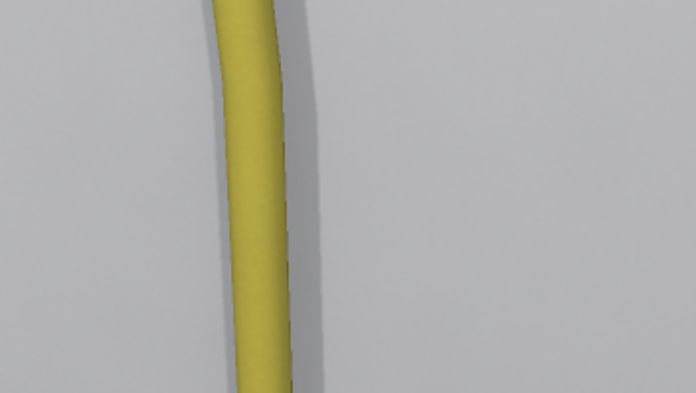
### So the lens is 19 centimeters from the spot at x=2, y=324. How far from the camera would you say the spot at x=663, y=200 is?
About 17.9 centimeters

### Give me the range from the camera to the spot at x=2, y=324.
19 centimeters

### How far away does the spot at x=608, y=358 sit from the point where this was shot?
About 18.6 centimeters

